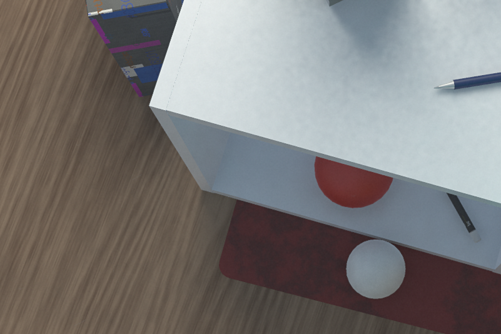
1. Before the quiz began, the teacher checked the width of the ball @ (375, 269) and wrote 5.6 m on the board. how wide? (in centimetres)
5.6 m can't be right. It looks like about 5.6 cm.
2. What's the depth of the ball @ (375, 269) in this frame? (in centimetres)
around 97.3 cm
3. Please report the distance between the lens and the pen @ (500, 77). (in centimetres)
around 76.3 cm
